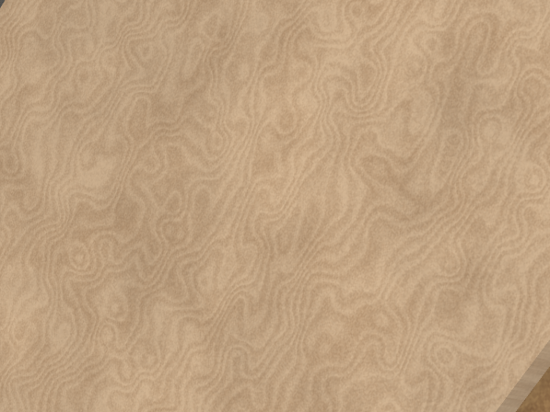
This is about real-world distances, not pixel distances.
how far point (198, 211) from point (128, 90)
0.043 m
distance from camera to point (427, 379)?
0.476 m
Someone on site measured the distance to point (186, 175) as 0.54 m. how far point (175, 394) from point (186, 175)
0.055 m
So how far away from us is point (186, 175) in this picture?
0.54 m
